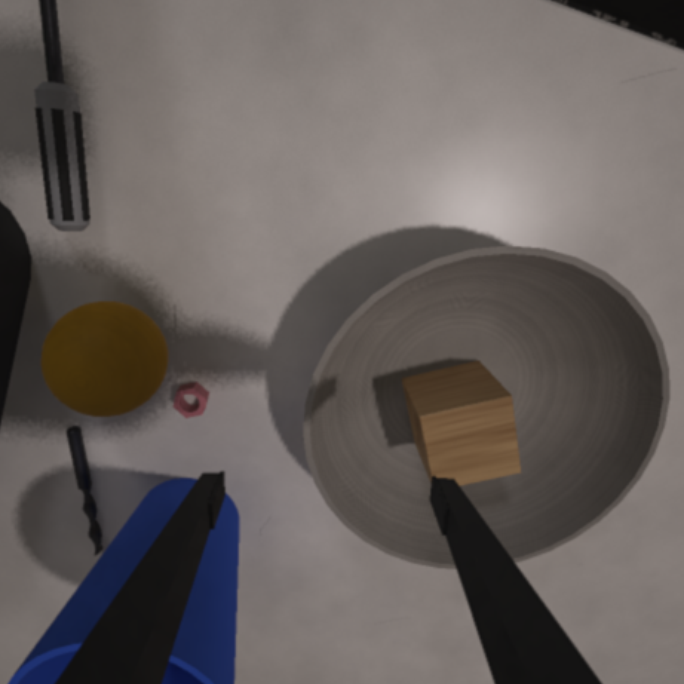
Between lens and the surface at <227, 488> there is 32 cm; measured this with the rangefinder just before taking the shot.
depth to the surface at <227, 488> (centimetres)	32
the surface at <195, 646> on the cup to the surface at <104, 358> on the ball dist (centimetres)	13.9
